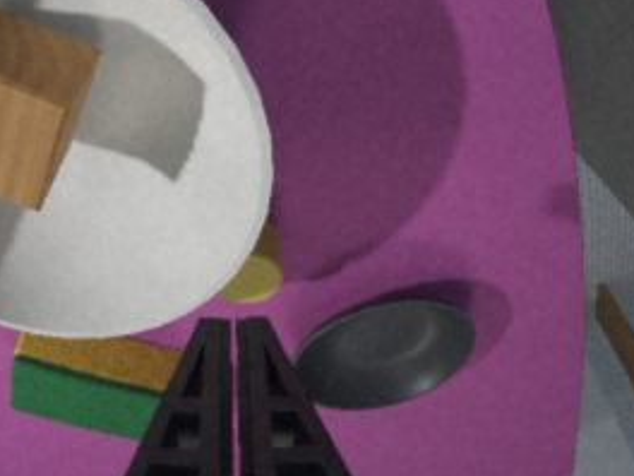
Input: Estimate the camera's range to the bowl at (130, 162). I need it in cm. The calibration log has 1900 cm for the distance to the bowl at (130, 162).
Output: I think there's been a mix-up: it looks like 19 cm, not 1900 cm.
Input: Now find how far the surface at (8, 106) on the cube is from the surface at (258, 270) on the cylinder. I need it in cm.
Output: Looks like 11.9 cm.
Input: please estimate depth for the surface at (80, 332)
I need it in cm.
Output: Around 18 cm.
